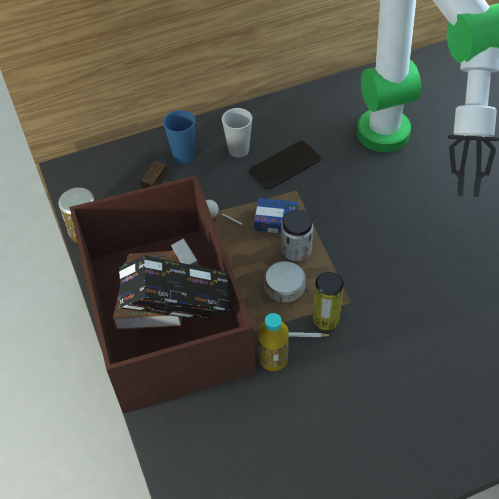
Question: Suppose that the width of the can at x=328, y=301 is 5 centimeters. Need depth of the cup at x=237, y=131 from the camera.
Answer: Approx. 166 centimeters.

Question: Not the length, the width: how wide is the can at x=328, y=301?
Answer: 5 centimeters.

